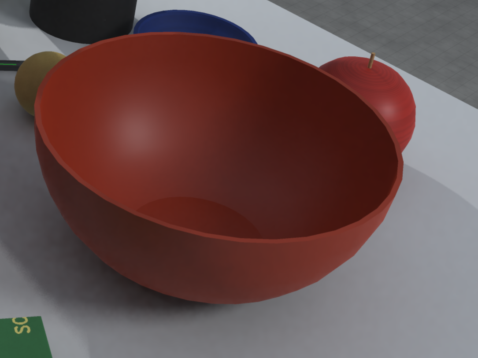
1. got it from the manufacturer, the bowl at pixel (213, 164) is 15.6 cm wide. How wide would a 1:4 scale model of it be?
That comes to 3.9 cm.
